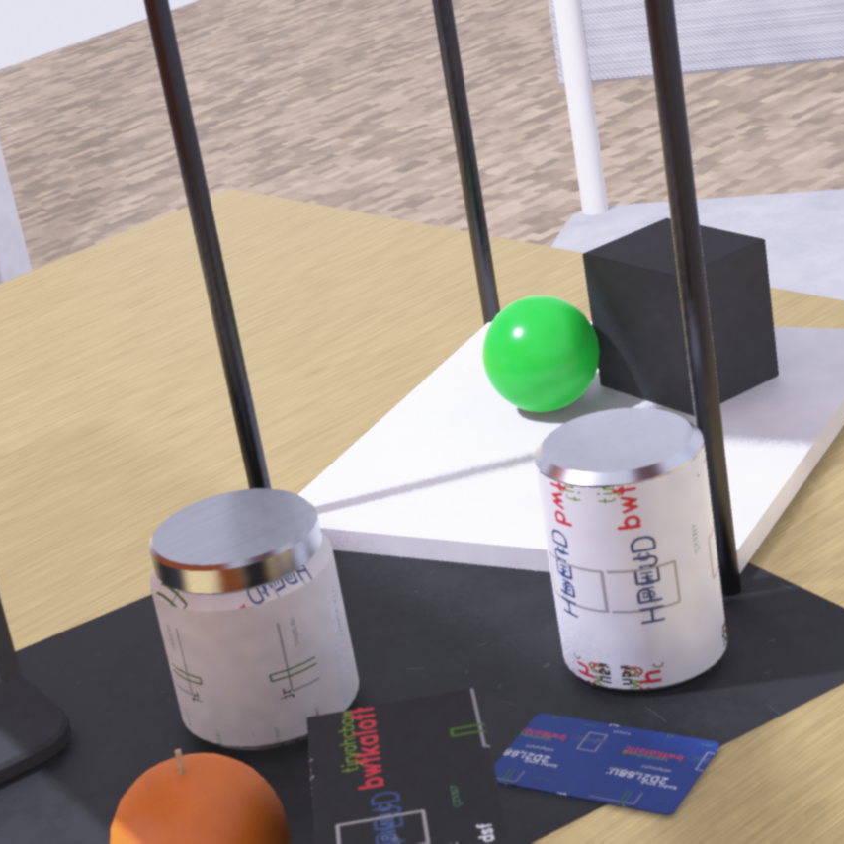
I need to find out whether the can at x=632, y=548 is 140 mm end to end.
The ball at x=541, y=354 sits 1129 mm from the camera.
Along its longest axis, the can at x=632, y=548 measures 126 mm.
